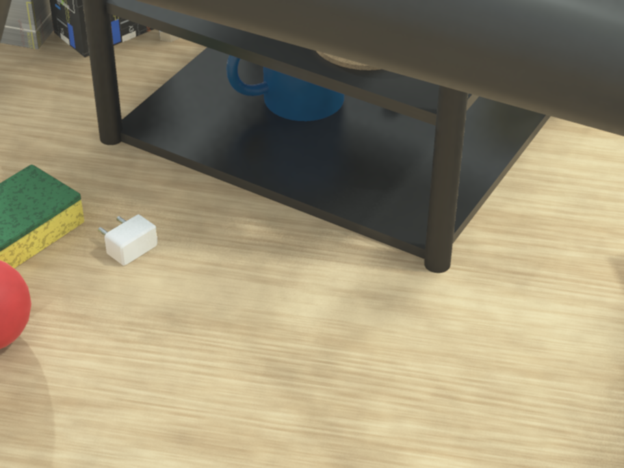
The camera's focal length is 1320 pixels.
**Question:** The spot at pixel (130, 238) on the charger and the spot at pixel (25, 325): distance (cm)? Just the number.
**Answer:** 11.6

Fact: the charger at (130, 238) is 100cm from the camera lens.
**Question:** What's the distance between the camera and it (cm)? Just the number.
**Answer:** 100

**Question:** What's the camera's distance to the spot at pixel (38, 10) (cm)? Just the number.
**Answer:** 121.6

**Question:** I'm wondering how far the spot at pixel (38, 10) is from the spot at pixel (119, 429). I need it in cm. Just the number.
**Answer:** 48.7

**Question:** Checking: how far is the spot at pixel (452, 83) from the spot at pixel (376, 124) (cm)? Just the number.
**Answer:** 59.7

